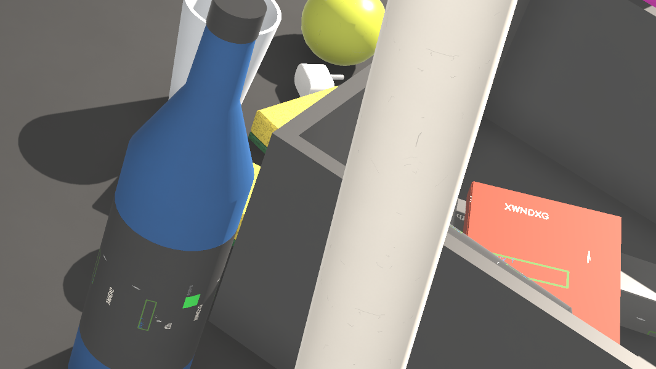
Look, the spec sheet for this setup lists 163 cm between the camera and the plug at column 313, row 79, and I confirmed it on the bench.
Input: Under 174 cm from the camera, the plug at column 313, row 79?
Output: yes
